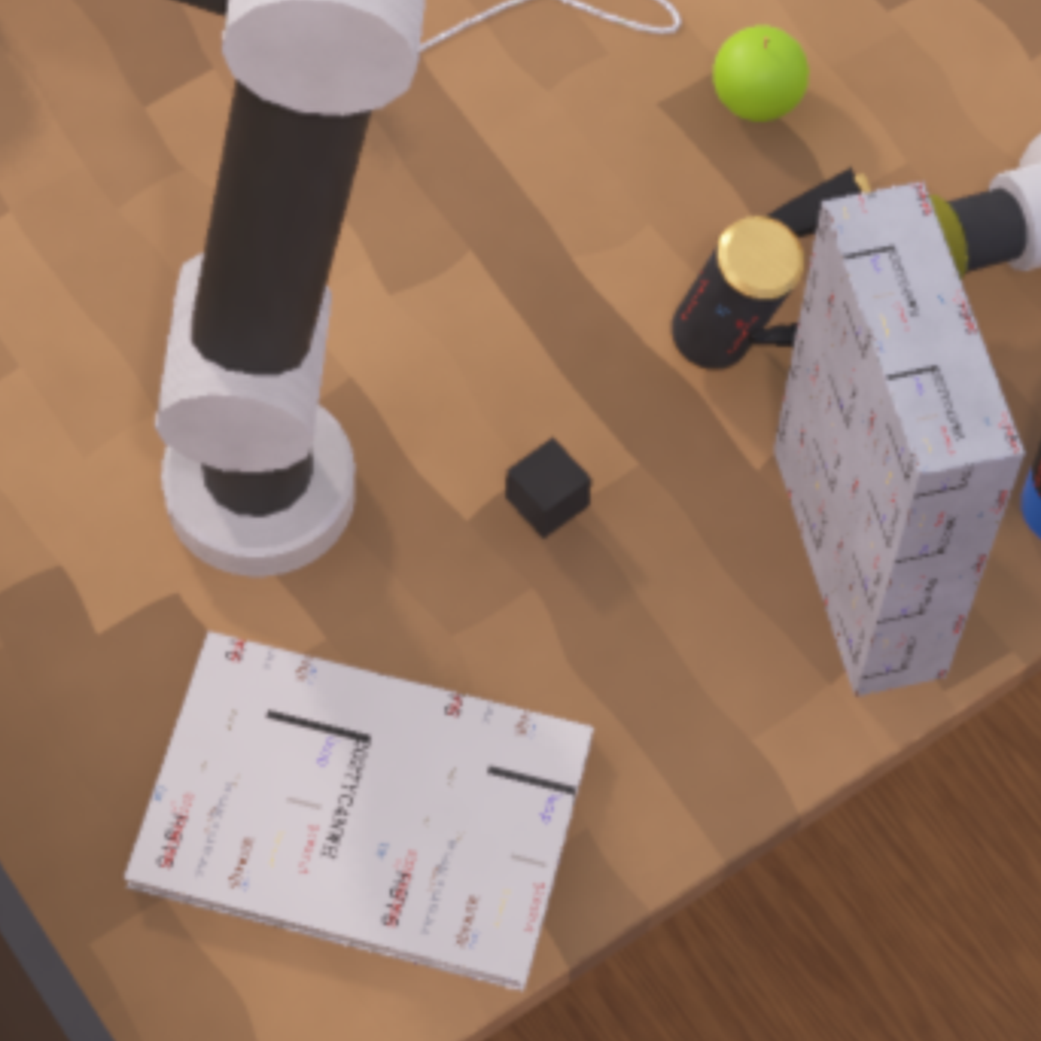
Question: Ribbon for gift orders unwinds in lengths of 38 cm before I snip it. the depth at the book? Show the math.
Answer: Real size ≈ 16.5 cm
Edge pixels: (324, 939), (392, 679)
Apparent size = √((392 − 324)² + (939 − 679)²) = 269 px
Focal length ≈ 3000 px
Depth = focal length × real size ÷ apparent size = 3000 × 16.5 ÷ 269 = 184.0 cm
